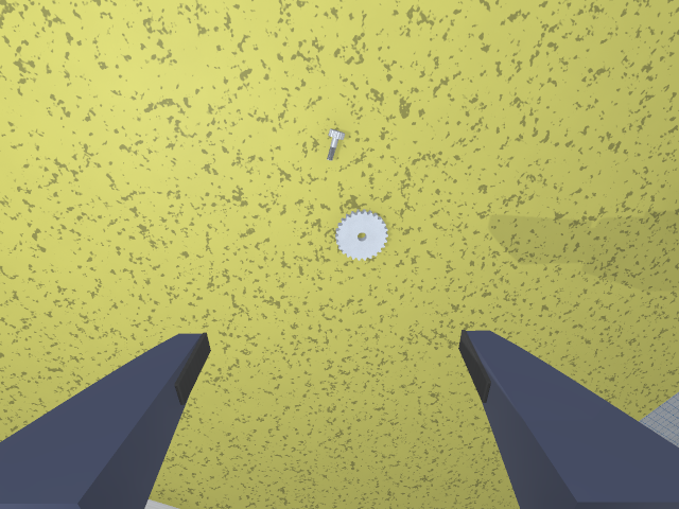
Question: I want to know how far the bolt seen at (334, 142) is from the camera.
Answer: Close to 0.316m.

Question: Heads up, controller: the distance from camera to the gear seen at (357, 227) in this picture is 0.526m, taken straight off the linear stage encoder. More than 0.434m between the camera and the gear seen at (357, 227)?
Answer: yes

